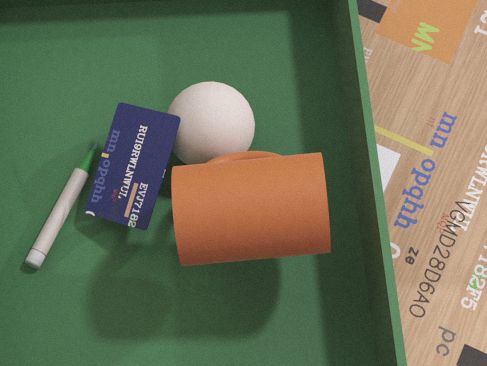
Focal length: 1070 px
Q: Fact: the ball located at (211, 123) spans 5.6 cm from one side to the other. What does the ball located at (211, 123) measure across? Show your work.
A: True size ≈ 5.6 cm (your figure)
So the width is 5.6 cm.
